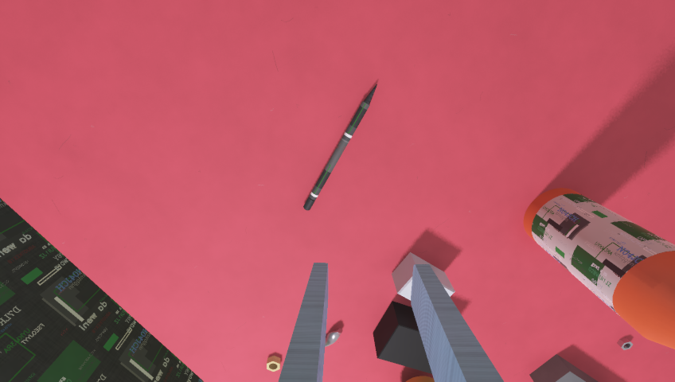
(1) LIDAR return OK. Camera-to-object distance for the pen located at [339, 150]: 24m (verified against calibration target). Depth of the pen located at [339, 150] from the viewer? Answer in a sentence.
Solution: That 24m doesn't fit this picture. I'd estimate 0.302m.
